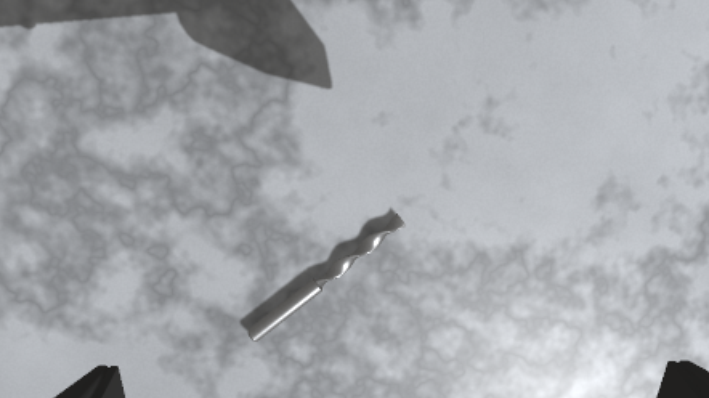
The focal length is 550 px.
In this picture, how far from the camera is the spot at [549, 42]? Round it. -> 18 centimetres or so.
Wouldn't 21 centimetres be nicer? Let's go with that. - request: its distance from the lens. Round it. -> Roughly 18 centimetres.
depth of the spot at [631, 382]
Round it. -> The depth is 20 centimetres.
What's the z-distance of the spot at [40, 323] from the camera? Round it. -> Roughly 17 centimetres from the viewpoint.
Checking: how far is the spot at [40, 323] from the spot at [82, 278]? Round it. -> Looks like 2 centimetres.
